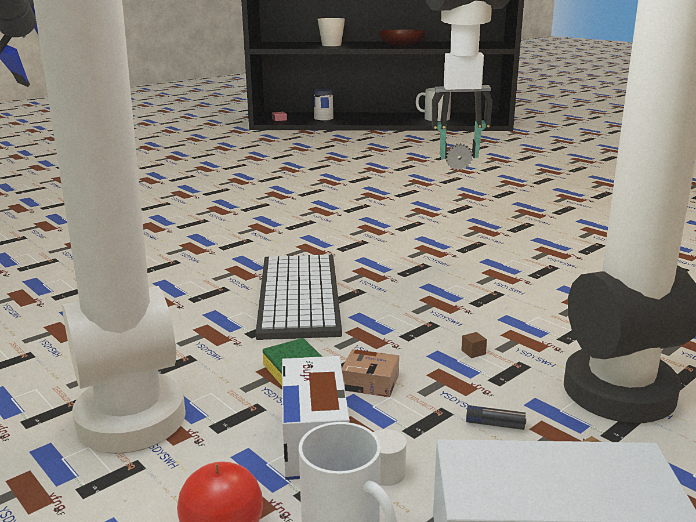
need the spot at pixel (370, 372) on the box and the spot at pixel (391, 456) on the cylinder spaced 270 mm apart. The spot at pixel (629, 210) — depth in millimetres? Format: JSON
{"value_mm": 811}

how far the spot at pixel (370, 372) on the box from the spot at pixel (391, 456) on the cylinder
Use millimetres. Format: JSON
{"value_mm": 180}

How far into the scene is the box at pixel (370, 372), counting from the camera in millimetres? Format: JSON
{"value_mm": 922}

